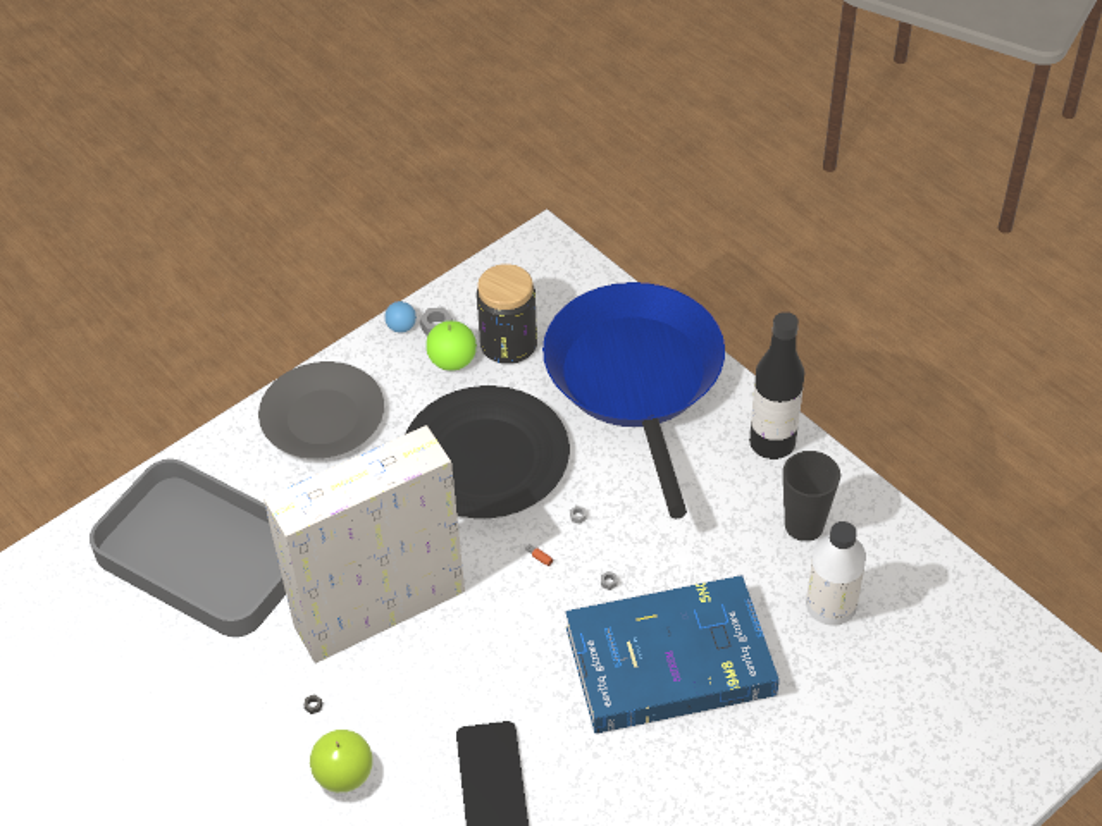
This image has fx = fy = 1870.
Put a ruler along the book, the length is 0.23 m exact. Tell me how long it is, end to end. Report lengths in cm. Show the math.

Actual size = 23.0 cm (your figure)
Answer: 23.0 cm
